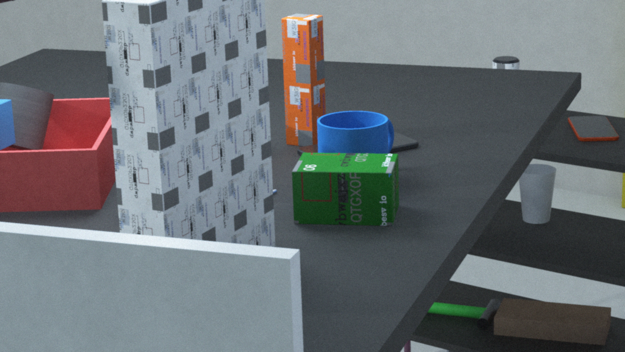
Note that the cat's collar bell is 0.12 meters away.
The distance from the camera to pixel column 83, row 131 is 1.91 meters.
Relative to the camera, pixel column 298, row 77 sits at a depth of 1.88 meters.
